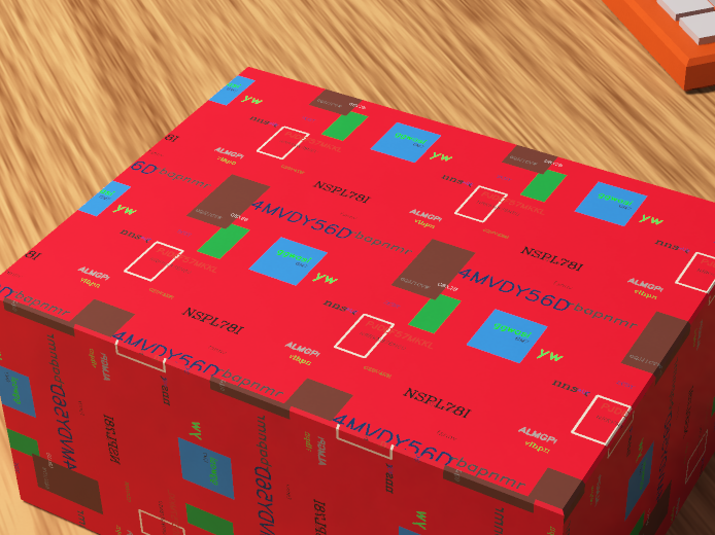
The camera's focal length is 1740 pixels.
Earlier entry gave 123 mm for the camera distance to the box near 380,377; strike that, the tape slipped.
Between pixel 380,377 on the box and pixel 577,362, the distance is 46 mm.
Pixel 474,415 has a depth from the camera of 394 mm.
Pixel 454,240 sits 447 mm from the camera.
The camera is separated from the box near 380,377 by 405 mm.
